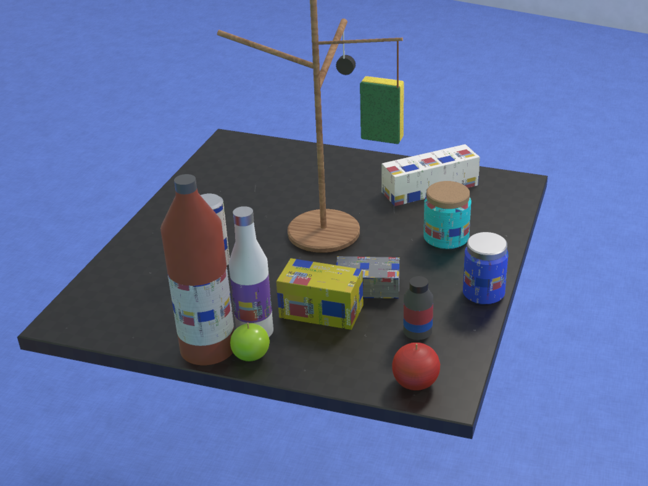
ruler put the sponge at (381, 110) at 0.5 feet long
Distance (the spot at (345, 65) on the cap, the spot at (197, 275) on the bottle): 2.5 feet
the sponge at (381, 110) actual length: 0.5 feet
